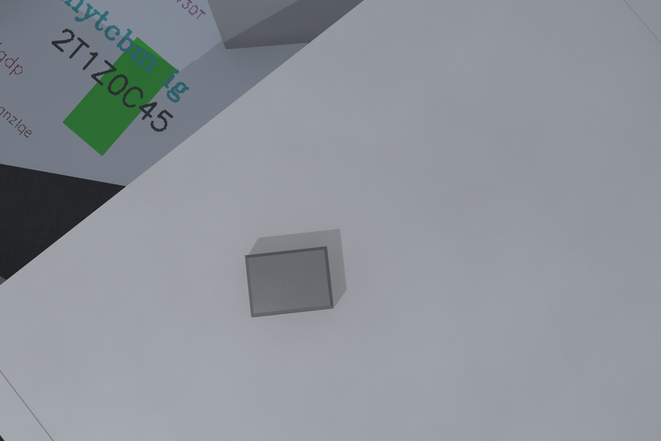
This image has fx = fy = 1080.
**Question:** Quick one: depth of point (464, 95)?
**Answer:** I'd say 459 millimetres.

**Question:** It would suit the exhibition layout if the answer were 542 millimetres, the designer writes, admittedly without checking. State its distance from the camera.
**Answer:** About 459 millimetres.

